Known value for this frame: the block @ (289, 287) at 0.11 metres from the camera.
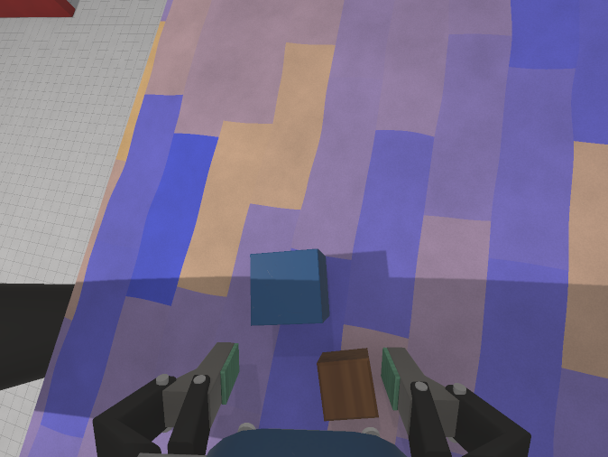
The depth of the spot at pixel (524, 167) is 0.13 metres.
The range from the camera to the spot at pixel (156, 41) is 0.193 metres.
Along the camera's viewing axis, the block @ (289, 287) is 0.11 metres out.
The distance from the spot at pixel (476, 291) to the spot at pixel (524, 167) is 0.064 metres.
